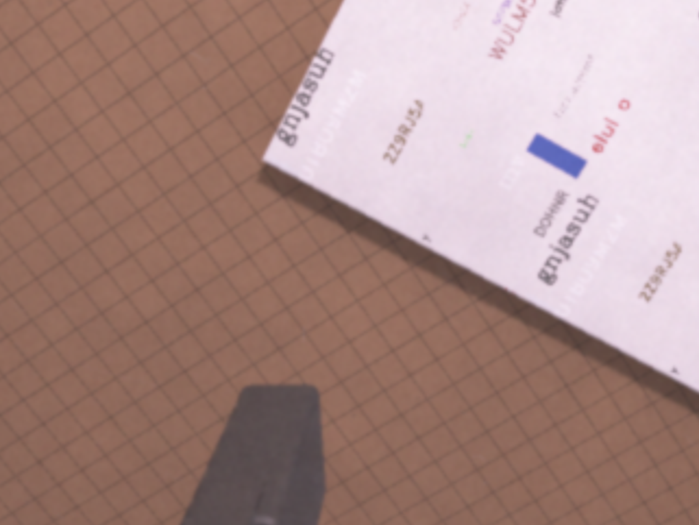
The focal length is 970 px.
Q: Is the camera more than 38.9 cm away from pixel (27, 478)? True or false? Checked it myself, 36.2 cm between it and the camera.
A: false
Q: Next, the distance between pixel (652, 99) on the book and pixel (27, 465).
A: about 25.1 cm
